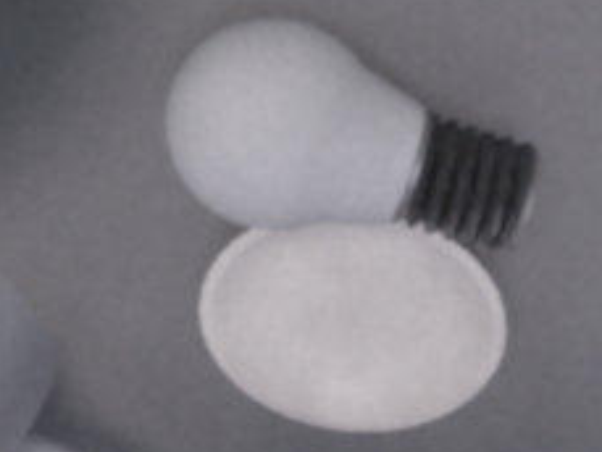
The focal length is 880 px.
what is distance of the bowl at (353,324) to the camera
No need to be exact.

I'd estimate 24 cm.

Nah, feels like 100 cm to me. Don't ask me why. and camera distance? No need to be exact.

The bowl at (353,324) sits about 24 cm away.

